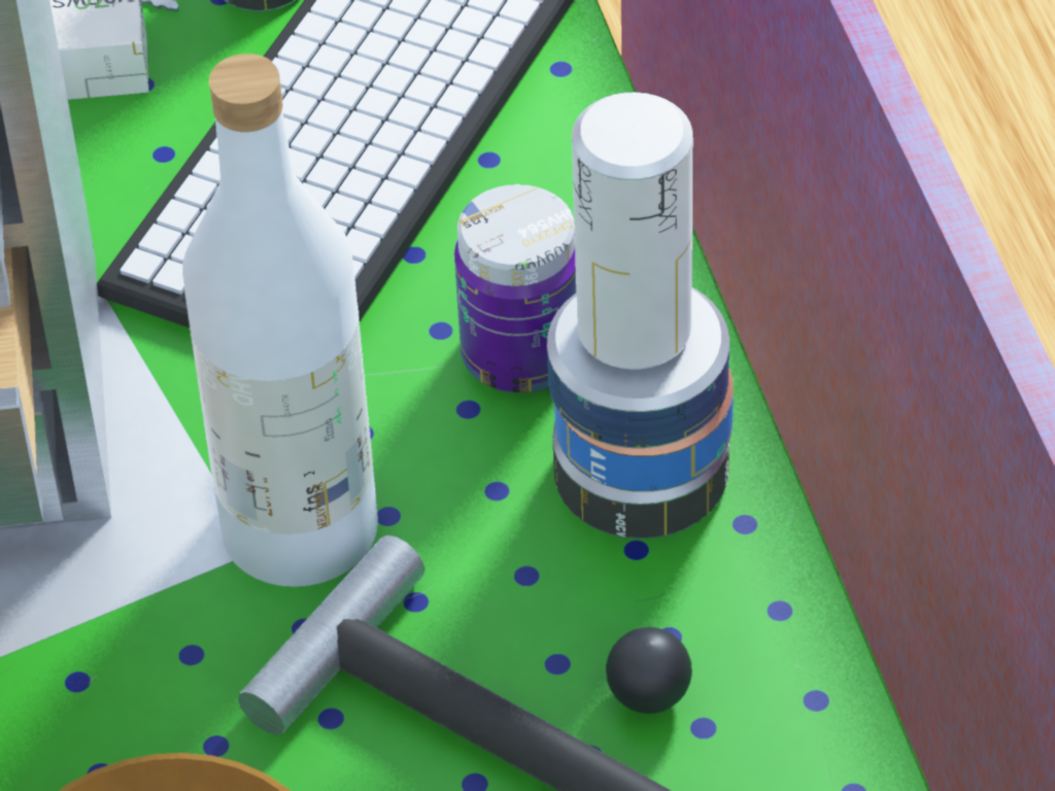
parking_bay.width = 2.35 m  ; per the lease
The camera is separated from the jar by 1.78 m.
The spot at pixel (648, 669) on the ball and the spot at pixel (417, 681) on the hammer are 0.11 m apart.
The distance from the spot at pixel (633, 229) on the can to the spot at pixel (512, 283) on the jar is 0.15 m.
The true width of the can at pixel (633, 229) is 0.05 m.
